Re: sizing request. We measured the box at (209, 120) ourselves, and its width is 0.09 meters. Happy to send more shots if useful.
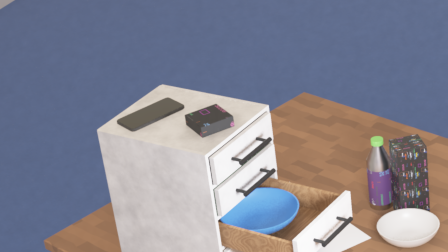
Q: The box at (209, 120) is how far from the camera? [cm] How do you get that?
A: Actual size = 9.0 cm (from the question)
Edge pixels: (189, 127), (229, 113)
Size in pixels = √((229 − 189)² + (127 − 113)²) = 42 px
Focal length ≈ 1250 px
Depth = focal length × actual size / size in pixels = 1250 × 9.0 / 42 = 267.9 cm
